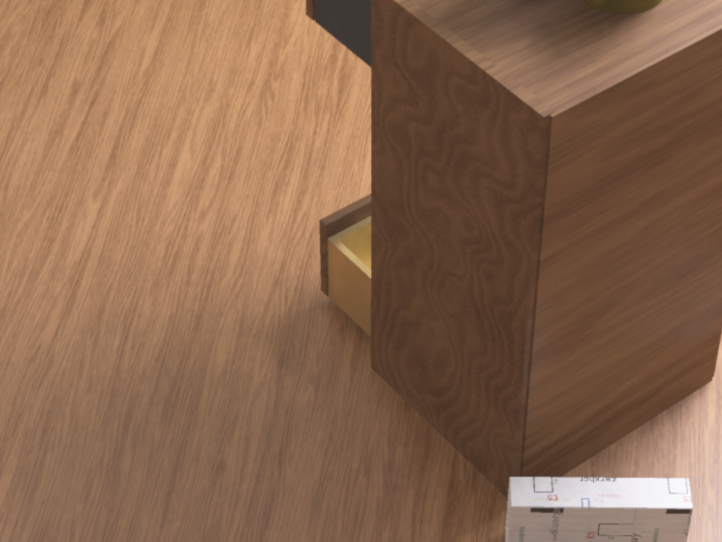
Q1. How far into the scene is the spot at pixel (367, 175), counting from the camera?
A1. 2.35 metres

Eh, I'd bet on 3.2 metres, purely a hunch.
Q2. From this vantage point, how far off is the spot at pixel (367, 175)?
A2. 2.35 metres

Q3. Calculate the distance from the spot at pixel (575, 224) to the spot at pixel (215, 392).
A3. 0.52 metres

